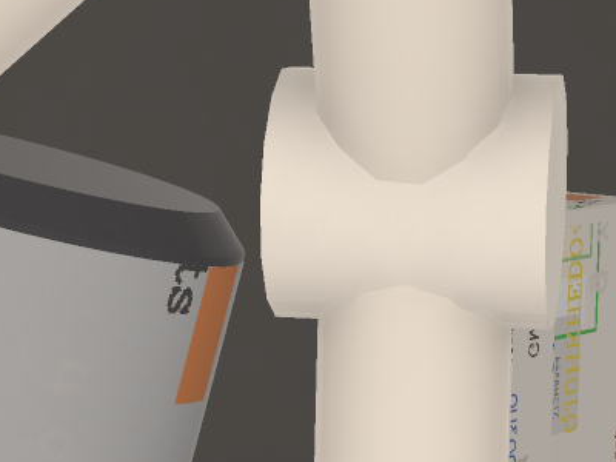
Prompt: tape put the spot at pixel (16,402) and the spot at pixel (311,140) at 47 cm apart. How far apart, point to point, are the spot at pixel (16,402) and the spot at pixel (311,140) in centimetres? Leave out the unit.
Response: 47

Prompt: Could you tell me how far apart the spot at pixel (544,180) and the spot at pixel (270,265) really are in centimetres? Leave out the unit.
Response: 7.9

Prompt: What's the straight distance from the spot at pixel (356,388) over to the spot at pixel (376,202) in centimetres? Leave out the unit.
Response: 5.5

